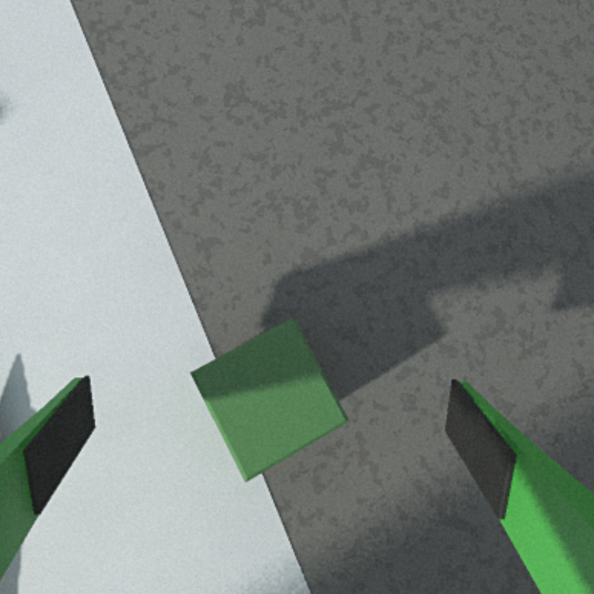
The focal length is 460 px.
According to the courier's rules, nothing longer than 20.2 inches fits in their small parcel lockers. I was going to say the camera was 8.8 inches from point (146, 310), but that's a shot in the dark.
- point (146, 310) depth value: 7.1 inches
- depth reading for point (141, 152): 7.5 inches
